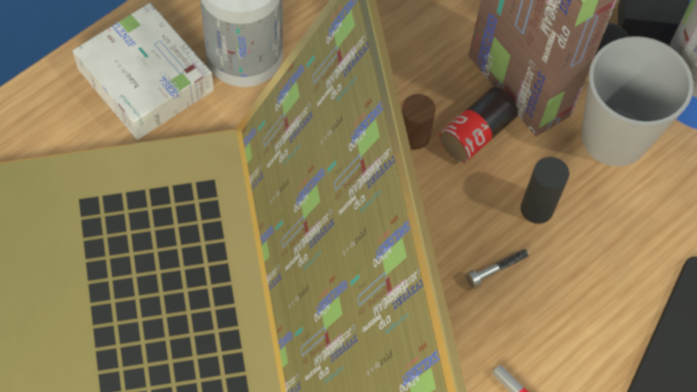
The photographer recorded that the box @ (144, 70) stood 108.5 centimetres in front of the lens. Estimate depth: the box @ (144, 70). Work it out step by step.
Depth = 108.5 cm (as stated)
So the depth is 108.5 cm.
